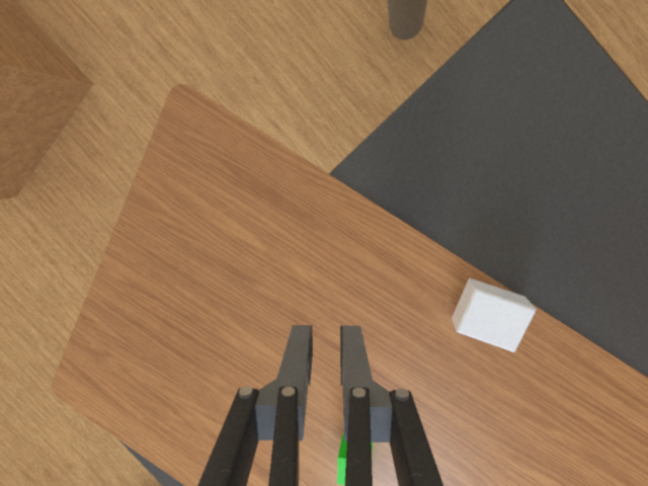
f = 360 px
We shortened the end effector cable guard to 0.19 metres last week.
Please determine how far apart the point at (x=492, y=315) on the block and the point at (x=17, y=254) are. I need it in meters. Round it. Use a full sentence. A straight line from the point at (x=492, y=315) on the block to the point at (x=17, y=254) would be 1.75 metres long.
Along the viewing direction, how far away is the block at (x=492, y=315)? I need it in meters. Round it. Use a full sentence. The block at (x=492, y=315) sits 0.24 metres from the camera.
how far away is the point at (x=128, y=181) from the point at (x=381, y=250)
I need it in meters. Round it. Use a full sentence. The point at (x=381, y=250) and the point at (x=128, y=181) are 1.22 metres apart.
